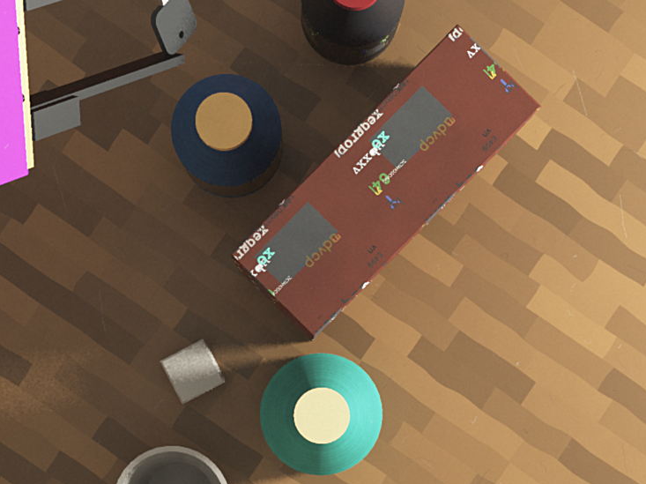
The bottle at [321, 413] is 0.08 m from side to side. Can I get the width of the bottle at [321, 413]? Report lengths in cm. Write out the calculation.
Physical size ≈ 8.0 cm (as stated)
No estimate is needed, so the answer is 8.0 cm.
